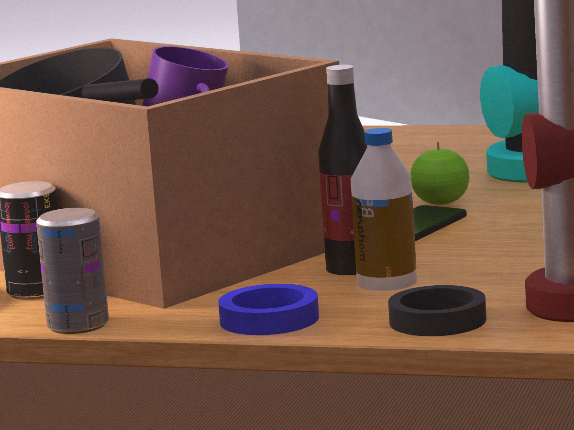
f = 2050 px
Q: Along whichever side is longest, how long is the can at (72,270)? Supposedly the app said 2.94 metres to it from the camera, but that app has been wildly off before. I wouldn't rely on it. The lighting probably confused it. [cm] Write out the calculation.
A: Depth: about 215.0 cm
Edges: (66, 208), (79, 333)
Apparent size = sqrt((79 - 66)^2 + (333 - 208)^2) = 126 px
Physical size = depth * apparent size / focal length = 215.0 * 126 / 2050 = 13.2 cm
